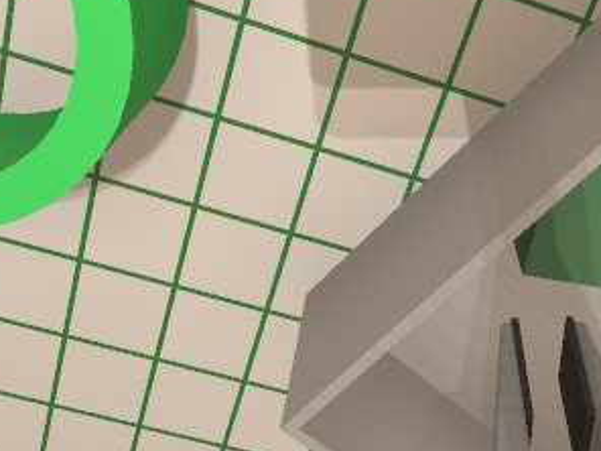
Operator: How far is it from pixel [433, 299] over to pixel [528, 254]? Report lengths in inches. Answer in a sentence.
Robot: Between pixel [433, 299] and pixel [528, 254], the distance is 1.4in.
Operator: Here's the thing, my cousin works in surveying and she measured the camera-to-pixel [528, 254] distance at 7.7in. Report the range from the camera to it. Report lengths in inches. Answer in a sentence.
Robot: The distance between the lens and pixel [528, 254] is 7.7in.
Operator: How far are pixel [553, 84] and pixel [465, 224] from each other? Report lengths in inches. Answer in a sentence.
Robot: Pixel [553, 84] and pixel [465, 224] are 1.8in apart.
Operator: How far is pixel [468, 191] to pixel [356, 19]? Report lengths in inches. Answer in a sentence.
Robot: The straight-line distance between pixel [468, 191] and pixel [356, 19] is 2.1in.
